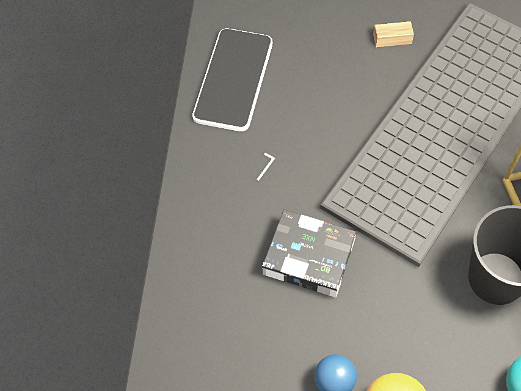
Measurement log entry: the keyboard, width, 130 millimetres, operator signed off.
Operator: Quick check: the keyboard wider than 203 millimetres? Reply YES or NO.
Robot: NO
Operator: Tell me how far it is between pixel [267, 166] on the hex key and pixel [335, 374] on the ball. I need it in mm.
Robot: 269 millimetres
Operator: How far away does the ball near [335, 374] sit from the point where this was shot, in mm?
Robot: 772 millimetres
